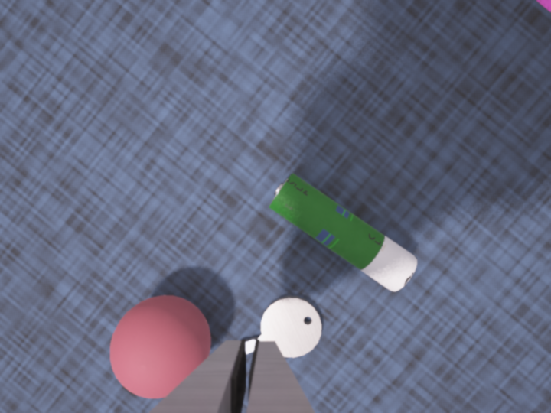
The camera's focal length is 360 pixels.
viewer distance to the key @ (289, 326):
0.163 metres
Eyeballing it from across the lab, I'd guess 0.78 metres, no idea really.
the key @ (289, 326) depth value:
0.163 metres
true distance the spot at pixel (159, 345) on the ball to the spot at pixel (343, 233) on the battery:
0.083 metres
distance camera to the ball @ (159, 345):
0.131 metres
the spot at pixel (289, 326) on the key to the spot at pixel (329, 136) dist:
0.089 metres
